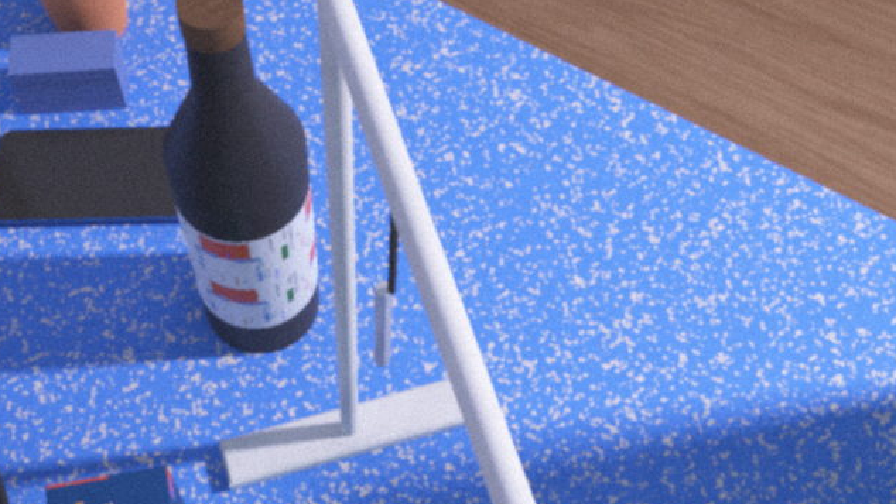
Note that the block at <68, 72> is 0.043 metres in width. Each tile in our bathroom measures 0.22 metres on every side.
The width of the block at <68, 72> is 0.043 metres.
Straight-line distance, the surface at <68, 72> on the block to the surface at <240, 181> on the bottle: 0.22 metres.
